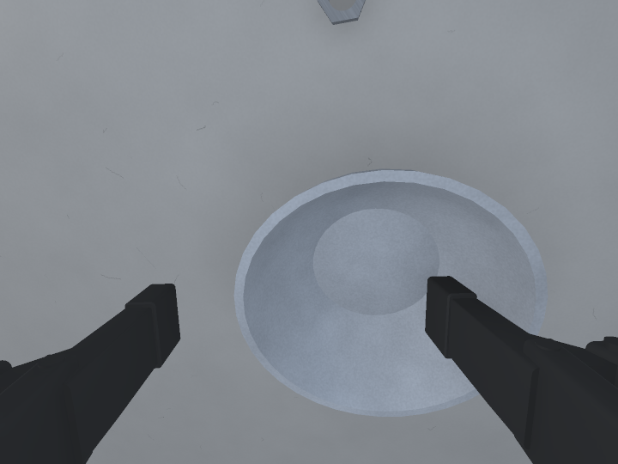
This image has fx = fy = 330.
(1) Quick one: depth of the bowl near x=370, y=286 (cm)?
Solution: 13.6 centimetres
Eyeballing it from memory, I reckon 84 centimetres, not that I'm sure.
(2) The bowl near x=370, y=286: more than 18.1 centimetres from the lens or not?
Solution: no
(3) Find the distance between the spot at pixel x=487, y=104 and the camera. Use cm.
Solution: 10.6 centimetres
